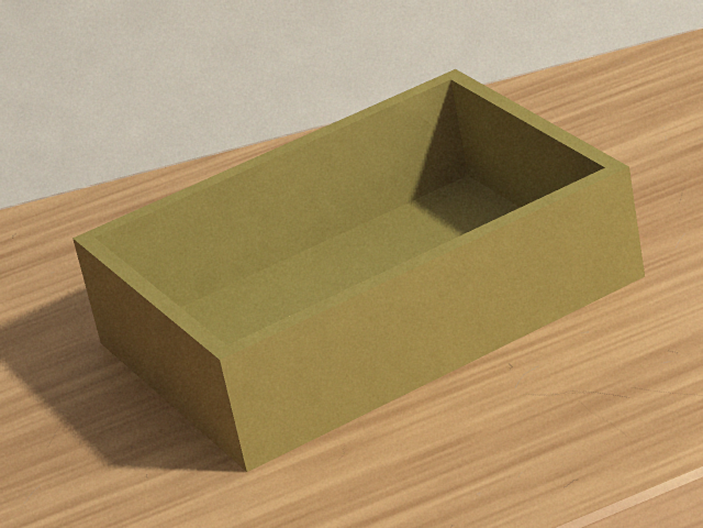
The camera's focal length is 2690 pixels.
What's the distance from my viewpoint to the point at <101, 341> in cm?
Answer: about 91 cm
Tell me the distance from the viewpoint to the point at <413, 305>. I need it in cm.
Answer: about 84 cm
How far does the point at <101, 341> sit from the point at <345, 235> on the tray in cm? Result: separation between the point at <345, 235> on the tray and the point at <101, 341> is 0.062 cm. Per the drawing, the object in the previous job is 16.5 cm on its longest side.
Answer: It looks closer to 9.4 cm, so I'd double-check that 0.062 cm.
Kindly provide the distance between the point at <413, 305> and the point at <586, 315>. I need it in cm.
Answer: about 6.6 cm
